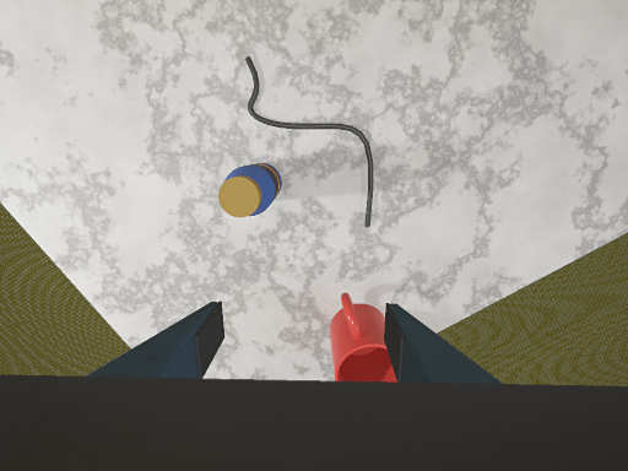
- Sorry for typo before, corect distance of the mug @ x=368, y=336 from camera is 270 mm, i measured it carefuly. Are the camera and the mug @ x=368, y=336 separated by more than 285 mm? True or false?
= false
